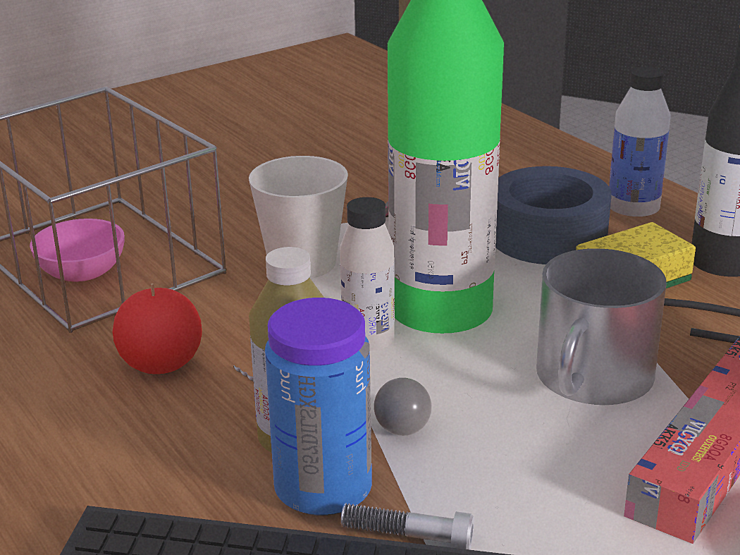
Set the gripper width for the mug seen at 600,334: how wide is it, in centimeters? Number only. 8.6
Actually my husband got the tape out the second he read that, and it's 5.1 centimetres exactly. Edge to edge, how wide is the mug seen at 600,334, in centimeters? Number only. 5.1
